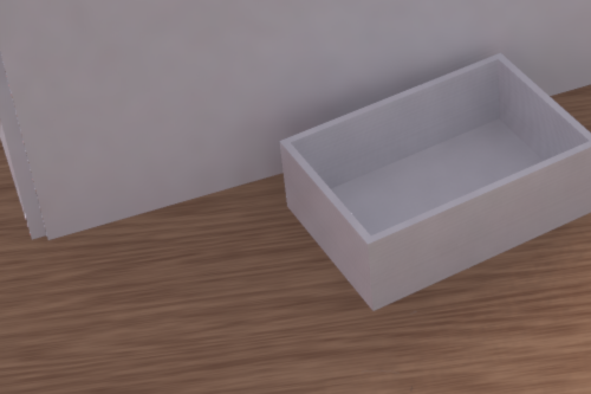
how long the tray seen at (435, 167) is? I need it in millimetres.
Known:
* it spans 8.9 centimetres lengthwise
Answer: 89
